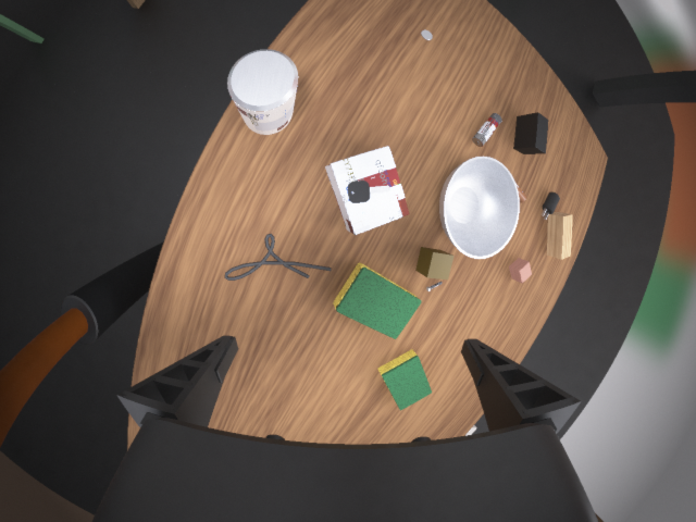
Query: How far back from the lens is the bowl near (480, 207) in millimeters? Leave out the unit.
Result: 421
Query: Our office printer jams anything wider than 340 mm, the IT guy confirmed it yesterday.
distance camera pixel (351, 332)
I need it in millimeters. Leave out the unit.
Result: 428
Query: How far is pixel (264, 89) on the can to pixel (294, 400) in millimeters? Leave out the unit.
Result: 460
